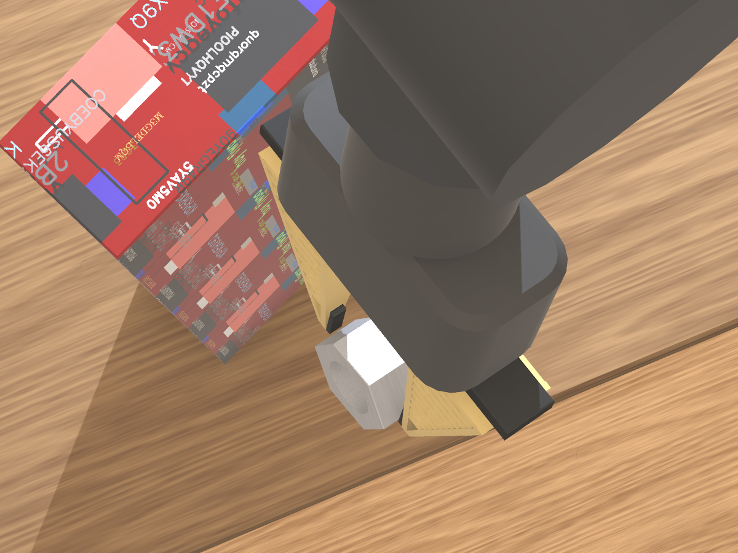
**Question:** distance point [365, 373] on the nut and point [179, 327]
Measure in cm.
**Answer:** 37.6cm.

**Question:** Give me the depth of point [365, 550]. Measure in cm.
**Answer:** 194.7cm.

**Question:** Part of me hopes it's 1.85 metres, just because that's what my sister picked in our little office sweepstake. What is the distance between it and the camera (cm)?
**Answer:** 194.7cm.

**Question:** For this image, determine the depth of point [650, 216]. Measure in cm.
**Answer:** 106.6cm.

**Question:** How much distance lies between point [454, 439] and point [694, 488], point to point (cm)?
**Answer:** 92.5cm.

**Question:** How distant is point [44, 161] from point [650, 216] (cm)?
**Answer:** 39.6cm.

